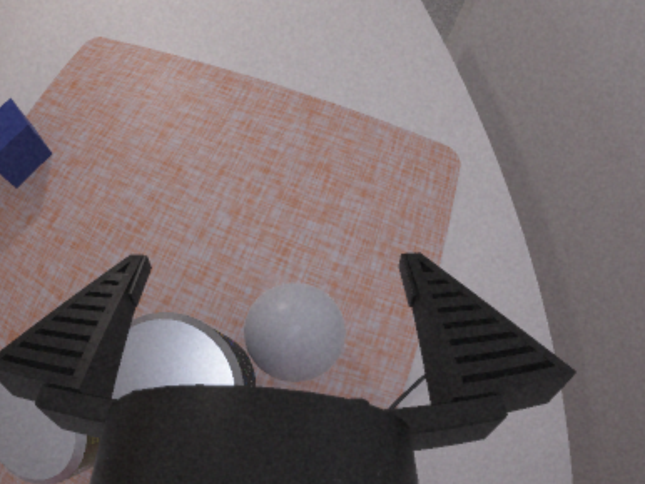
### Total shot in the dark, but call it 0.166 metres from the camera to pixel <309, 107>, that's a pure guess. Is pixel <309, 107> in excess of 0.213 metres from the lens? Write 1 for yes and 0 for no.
1

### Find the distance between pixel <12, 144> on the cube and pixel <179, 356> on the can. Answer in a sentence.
I get 0.258 metres.

